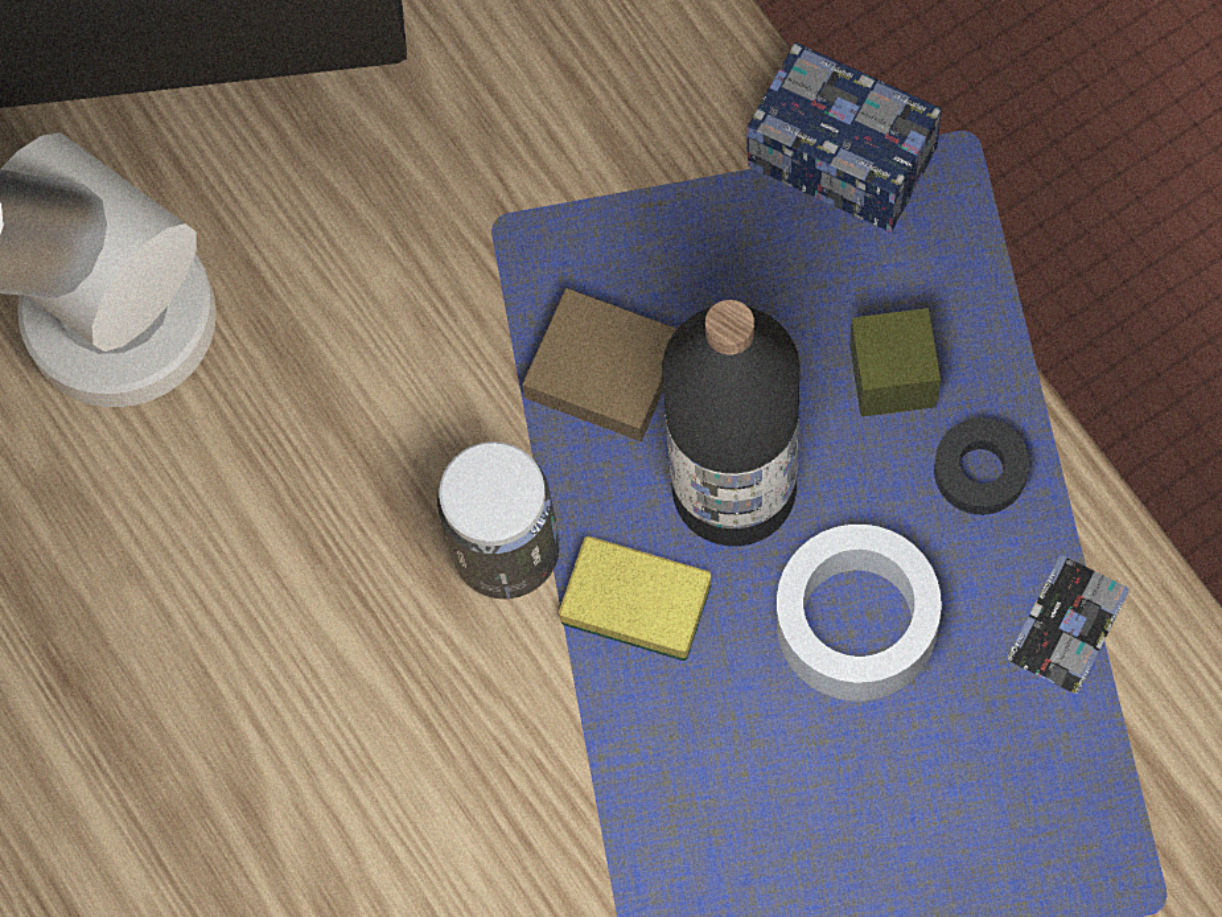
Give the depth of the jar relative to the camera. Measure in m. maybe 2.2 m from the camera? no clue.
2.09 m.
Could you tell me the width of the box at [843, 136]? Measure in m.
0.13 m.
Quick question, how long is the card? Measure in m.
0.08 m.
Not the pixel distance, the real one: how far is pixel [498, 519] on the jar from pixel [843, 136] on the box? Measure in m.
0.39 m.
